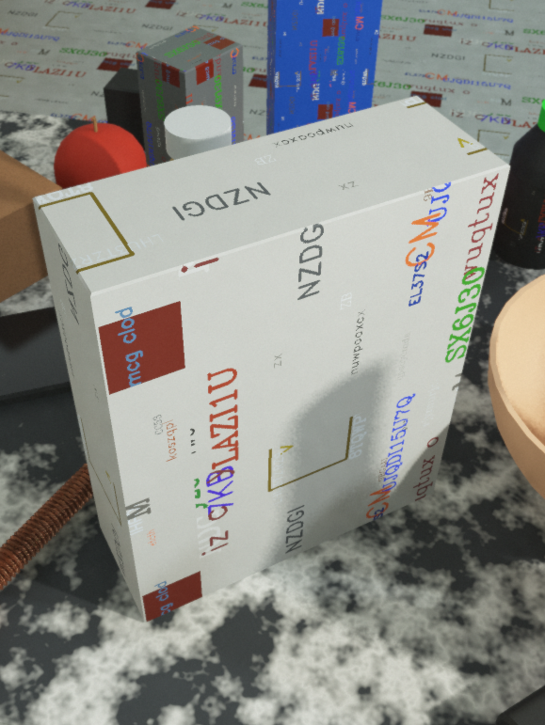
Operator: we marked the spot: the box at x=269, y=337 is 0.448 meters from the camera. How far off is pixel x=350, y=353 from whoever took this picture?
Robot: approx. 0.49 meters
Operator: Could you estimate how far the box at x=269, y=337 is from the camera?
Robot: 0.448 meters
